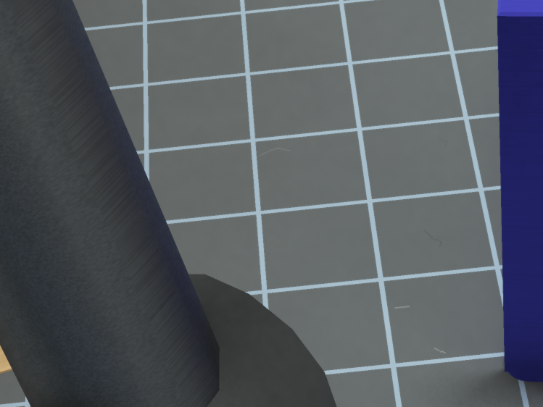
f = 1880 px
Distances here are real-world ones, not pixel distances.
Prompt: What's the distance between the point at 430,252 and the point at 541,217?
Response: The direct distance between the point at 430,252 and the point at 541,217 works out to 15.8 cm.

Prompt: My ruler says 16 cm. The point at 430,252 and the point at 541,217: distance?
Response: The Euclidean distance from the point at 430,252 to the point at 541,217 measures 16 cm.

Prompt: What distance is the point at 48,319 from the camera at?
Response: The depth at the point at 48,319 is 48.1 cm.

